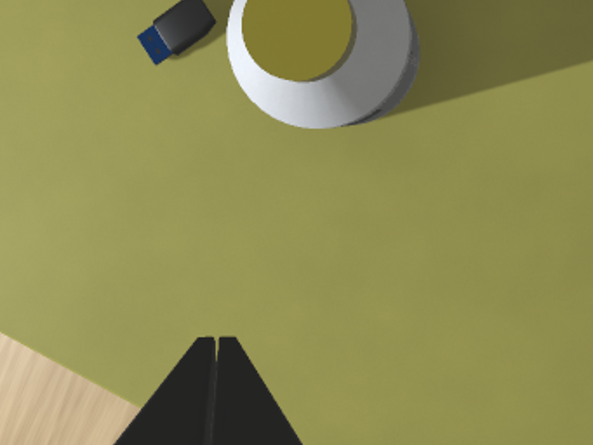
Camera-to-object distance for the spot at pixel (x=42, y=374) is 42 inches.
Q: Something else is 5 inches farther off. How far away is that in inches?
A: 47 inches.
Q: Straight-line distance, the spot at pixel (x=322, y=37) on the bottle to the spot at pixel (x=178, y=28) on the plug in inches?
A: 5 inches.
